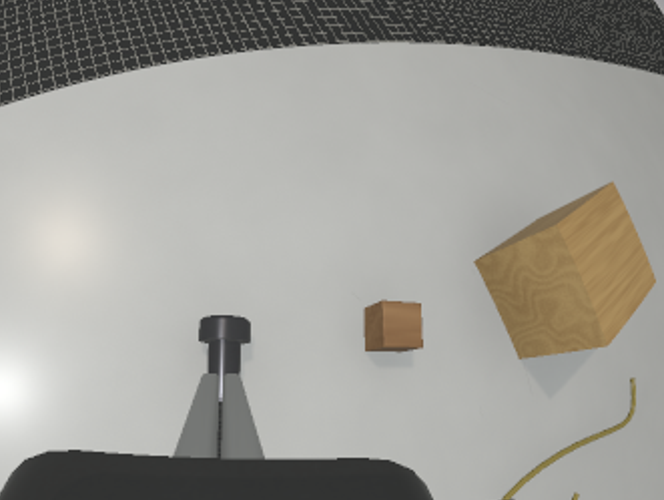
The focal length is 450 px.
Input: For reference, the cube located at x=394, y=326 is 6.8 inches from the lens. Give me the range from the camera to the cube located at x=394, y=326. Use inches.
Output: 6.8
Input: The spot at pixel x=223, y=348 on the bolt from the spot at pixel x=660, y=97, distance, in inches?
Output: 21.5
